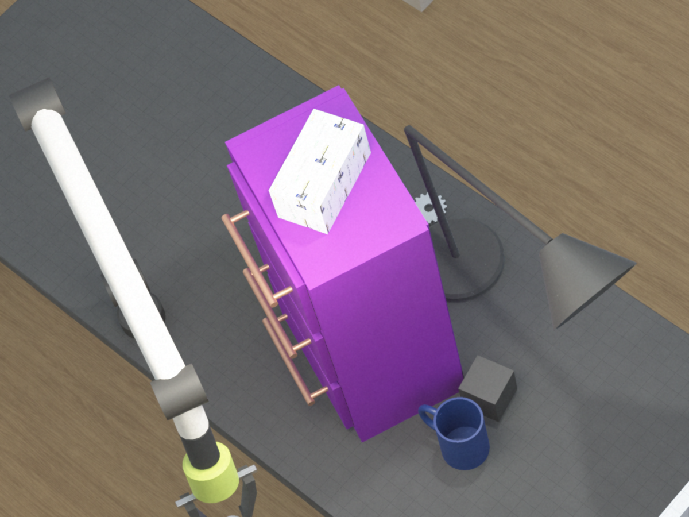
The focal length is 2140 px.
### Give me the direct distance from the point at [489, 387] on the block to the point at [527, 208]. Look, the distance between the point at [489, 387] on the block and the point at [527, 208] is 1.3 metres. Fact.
1.3 metres

